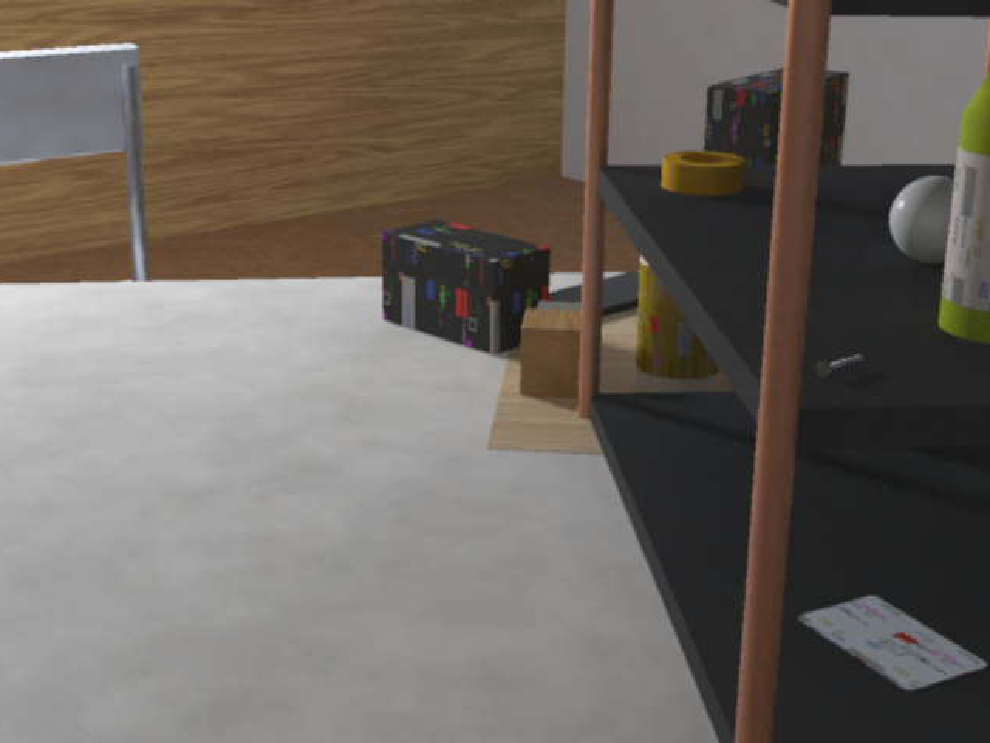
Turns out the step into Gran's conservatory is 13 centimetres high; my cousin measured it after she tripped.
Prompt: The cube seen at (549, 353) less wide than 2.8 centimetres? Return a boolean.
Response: False

